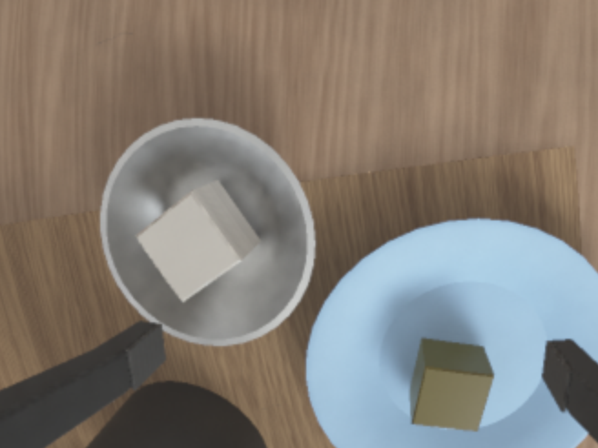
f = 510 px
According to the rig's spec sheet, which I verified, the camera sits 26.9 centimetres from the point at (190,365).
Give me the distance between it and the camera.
I'll go with the given 26.9 centimetres.
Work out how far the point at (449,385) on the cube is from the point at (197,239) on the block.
Straight line: 12.2 centimetres.
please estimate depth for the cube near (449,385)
Depth: 20.8 centimetres.
